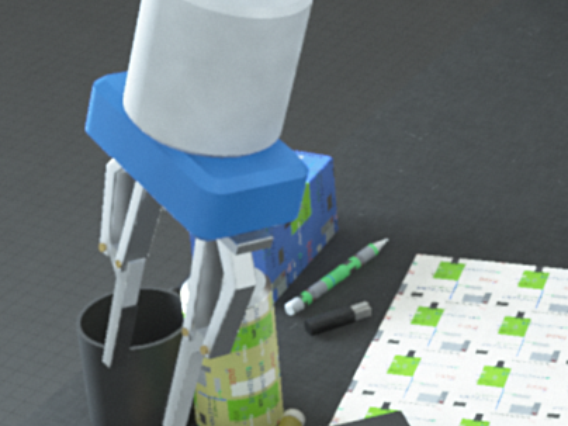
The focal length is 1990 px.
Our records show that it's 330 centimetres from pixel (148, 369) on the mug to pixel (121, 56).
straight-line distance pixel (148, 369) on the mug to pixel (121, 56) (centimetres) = 330
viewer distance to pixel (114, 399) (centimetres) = 191.7
